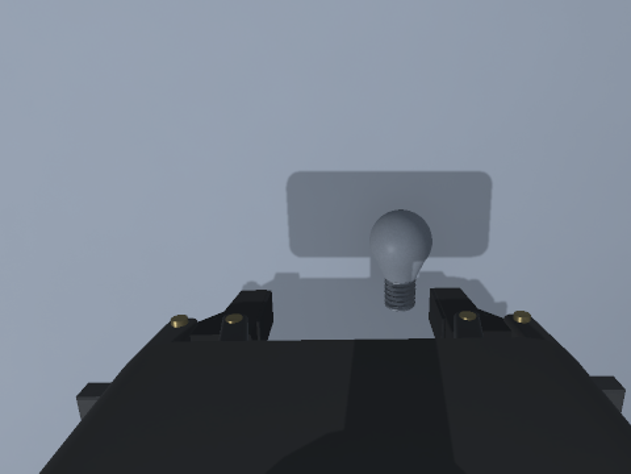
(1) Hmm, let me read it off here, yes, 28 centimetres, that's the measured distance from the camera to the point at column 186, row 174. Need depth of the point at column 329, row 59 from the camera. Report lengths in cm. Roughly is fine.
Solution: 25 centimetres
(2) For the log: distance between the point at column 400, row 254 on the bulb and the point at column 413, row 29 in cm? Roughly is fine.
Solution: 12 centimetres
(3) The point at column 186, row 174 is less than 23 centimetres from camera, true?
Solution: No
